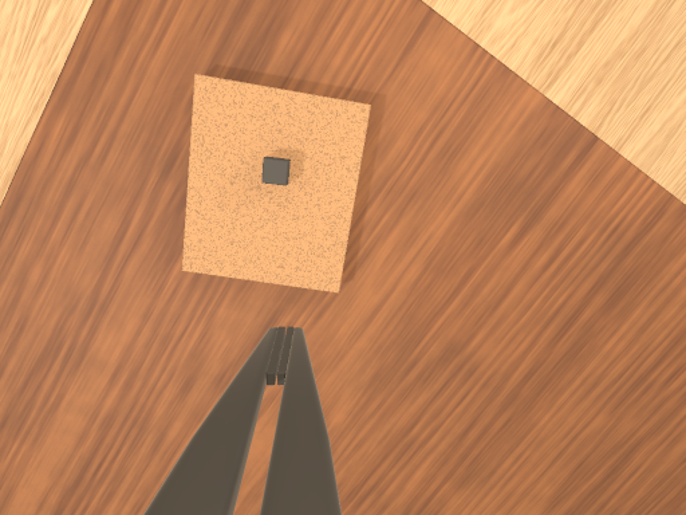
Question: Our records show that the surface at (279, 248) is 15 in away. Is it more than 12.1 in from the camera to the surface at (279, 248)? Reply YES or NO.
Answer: YES

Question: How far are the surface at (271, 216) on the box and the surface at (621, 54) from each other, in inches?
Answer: approx. 51.7 in

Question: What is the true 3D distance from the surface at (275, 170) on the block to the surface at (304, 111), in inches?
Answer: approx. 2.1 in

